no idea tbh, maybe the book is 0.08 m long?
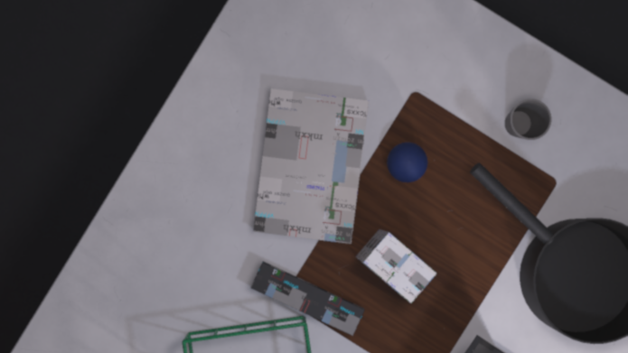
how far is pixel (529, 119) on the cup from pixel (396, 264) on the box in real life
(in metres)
0.37 m
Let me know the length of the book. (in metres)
0.24 m
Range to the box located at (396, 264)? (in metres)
1.7 m
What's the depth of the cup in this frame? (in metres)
1.86 m
